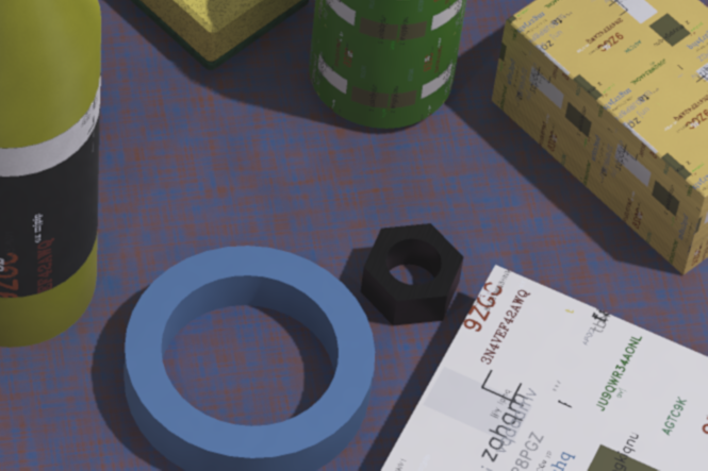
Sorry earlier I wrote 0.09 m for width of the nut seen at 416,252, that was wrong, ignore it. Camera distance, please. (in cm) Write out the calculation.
Actual span ≈ 4.0 cm
Edges: (368, 255), (453, 292)
Span in the image = sqrt((453 - 368)^2 + (292 - 255)^2) = 93 px
Focal length ≈ 3330 px
Depth = focal length * actual span / span in the image = 3330 * 4.0 / 93 = 143.2 cm
